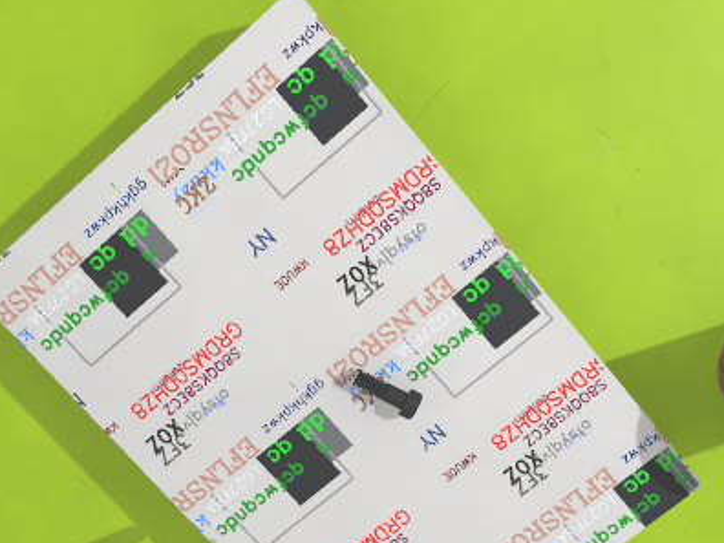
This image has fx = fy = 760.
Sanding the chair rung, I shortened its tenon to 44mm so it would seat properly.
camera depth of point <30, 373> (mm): 288
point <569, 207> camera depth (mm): 265
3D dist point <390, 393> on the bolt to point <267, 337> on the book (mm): 43
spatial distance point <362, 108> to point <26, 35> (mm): 124
